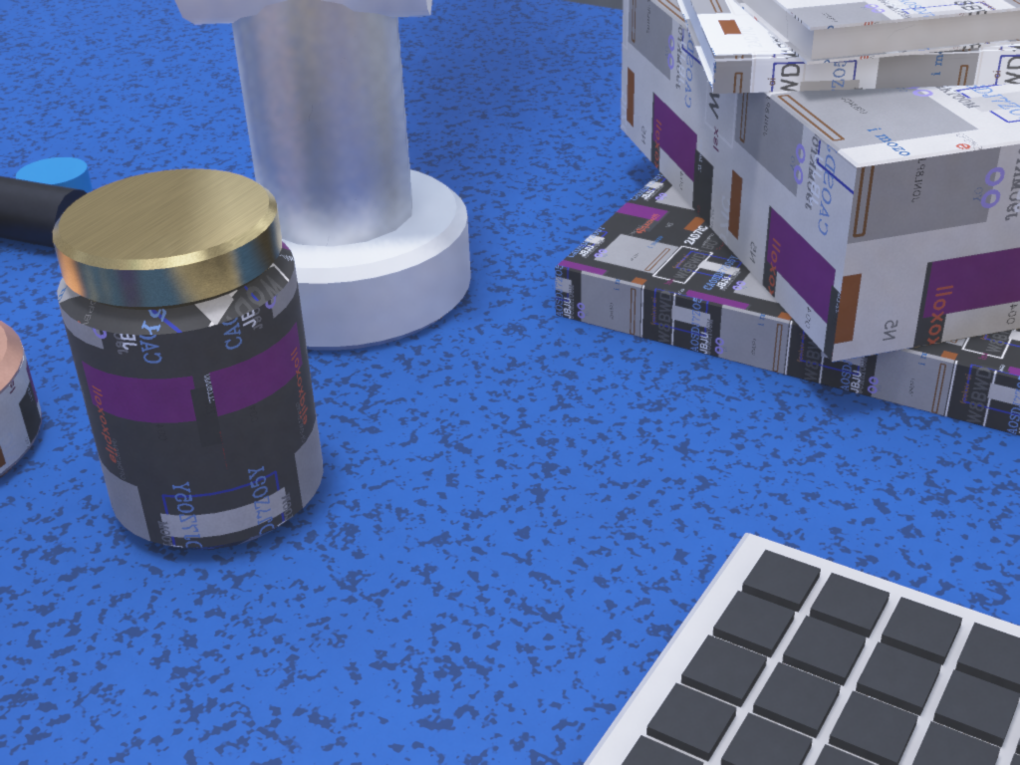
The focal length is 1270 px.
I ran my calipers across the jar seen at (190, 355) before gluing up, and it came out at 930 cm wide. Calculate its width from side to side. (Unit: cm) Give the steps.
930 cm can't be right, so I'll go by the picture.
Distance ≈ 36.4 cm
Opposite edges: (77, 375), (305, 343)
Span in the image = √((305 - 77)² + (375 - 343)²) = 230 px
Real span = distance · span in the image / focal length = 36.4 · 230 / 1270 = 6.6 cm
